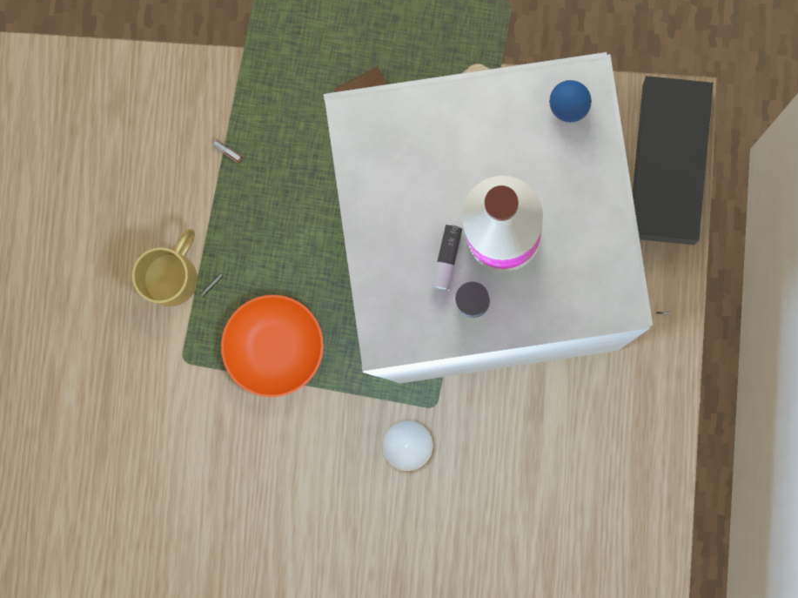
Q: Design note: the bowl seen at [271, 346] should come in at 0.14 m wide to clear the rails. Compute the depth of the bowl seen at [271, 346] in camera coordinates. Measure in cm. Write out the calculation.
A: Actual size ≈ 13.5 cm
Edge pixels: (221, 346), (322, 346)
Apparent size = 322 - 221 = 101 px
Focal length ≈ 1910 px
Depth = focal length · actual size / apparent size = 1910 · 13.5 / 101 = 255.3 cm
